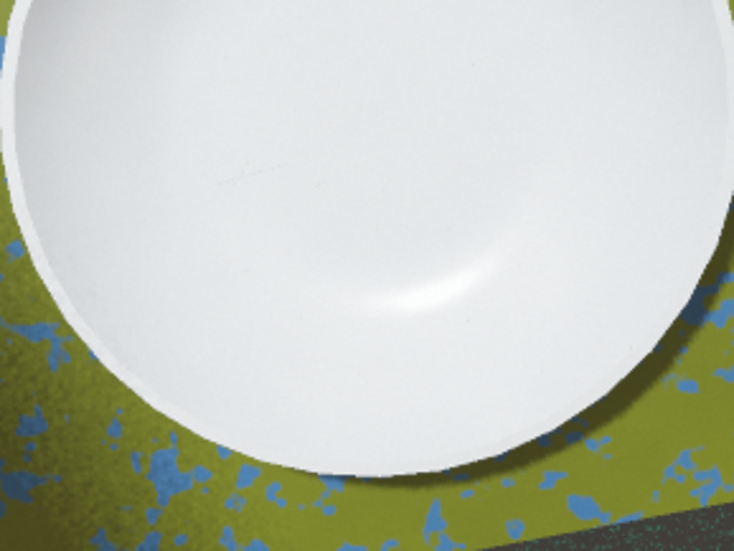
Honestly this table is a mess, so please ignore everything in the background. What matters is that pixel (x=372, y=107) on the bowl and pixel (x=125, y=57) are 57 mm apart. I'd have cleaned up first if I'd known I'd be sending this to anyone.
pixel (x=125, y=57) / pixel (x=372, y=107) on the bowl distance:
57 mm
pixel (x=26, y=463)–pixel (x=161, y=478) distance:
34 mm
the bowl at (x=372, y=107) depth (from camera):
357 mm
